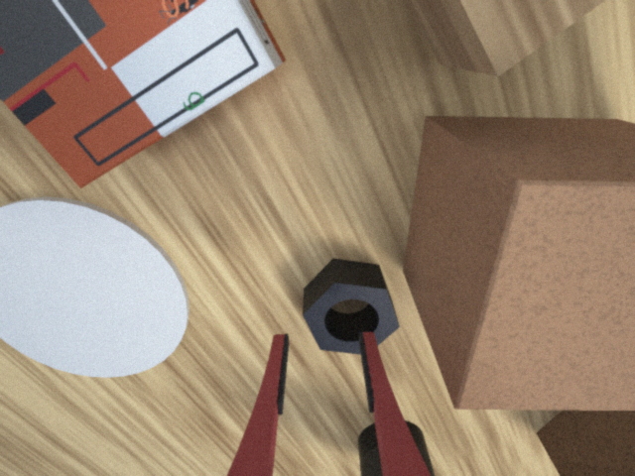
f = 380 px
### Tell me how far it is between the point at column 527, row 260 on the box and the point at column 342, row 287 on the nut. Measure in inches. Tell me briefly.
Roughly 3.3 in.

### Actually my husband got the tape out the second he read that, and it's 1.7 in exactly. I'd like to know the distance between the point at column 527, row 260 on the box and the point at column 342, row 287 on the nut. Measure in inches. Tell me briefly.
It comes to 1.7 in.

